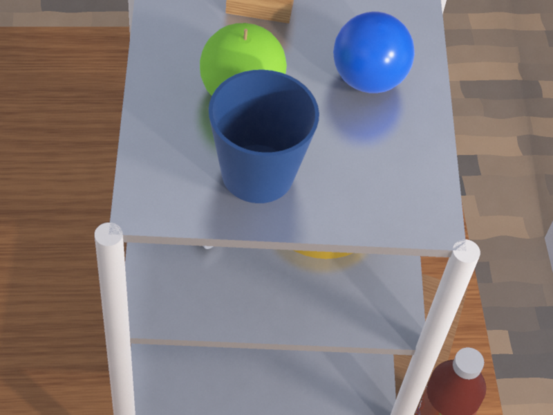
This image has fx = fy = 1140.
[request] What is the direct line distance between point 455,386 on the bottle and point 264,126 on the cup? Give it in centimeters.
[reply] 43.6 cm
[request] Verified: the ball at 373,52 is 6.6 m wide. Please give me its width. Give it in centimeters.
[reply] It looks closer to 6.6 cm, so I'd double-check that 6.6 m.
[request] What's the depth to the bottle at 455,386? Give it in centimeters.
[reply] 119.6 cm
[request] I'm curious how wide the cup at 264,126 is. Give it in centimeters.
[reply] 7.7 cm
